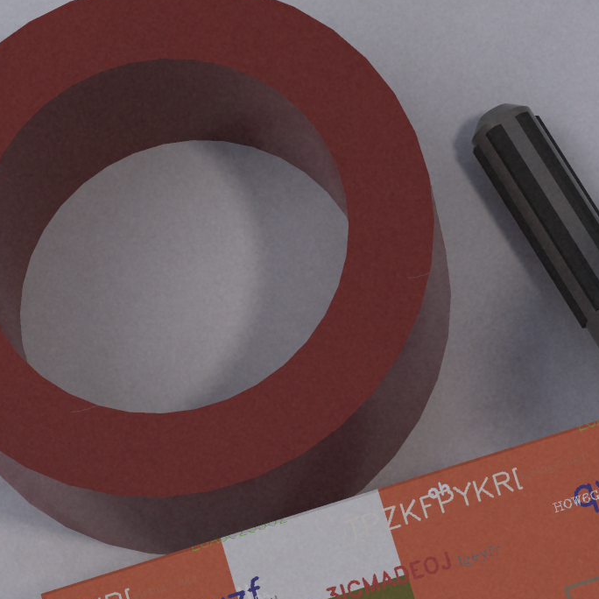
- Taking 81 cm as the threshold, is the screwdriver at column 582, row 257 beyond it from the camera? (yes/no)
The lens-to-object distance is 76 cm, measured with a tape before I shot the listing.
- No.
